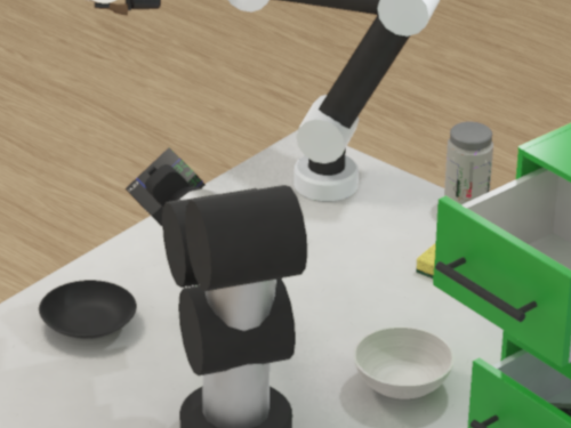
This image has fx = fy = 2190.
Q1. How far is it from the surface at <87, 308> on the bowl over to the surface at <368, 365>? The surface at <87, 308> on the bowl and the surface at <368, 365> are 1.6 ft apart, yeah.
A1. 1.6 ft

